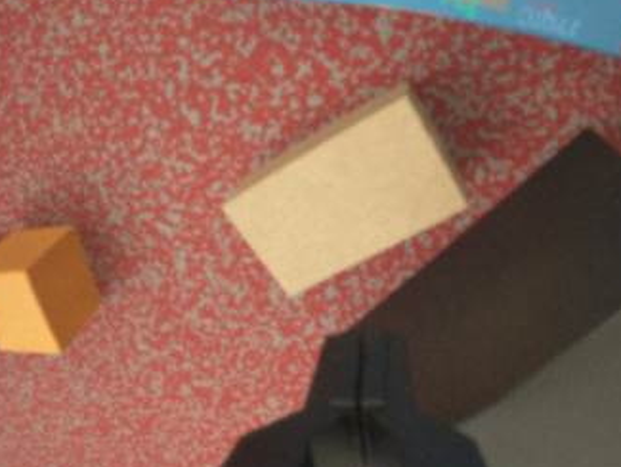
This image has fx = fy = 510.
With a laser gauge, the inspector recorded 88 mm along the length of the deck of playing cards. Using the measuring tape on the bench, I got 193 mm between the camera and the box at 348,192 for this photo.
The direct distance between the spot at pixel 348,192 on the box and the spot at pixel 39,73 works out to 170 mm.
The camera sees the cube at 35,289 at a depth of 228 mm.
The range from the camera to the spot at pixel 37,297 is 229 mm.
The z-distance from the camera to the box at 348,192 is 193 mm.
